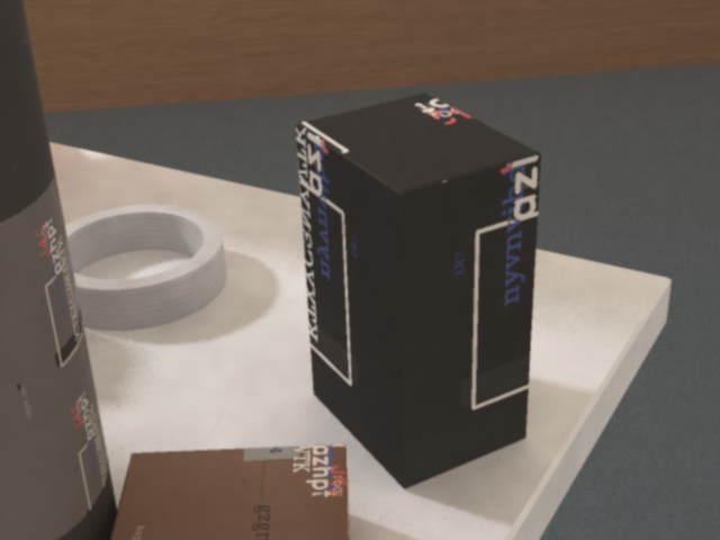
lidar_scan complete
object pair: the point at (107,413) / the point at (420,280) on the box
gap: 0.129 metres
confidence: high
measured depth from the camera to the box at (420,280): 0.289 metres
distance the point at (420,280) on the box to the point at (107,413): 0.129 metres
